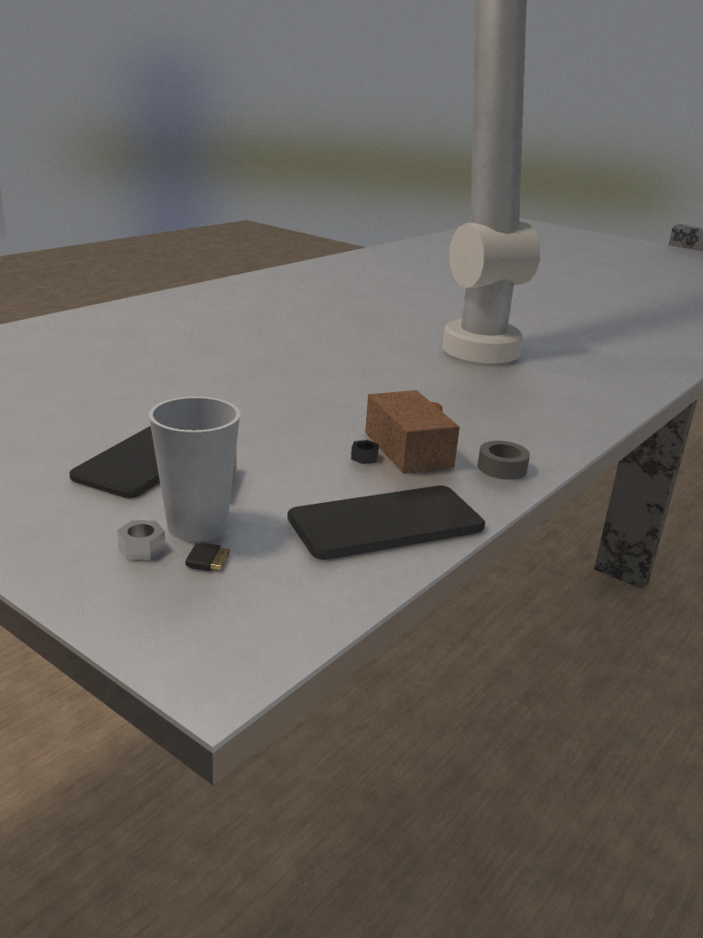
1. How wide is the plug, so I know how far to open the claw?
0.028 meters
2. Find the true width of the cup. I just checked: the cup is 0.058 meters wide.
0.058 meters
